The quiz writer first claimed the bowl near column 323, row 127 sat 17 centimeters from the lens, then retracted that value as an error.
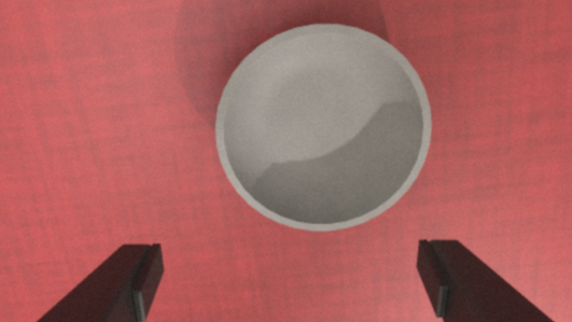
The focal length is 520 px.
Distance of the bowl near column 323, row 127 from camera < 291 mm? Yes
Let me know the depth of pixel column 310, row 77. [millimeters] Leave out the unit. 202
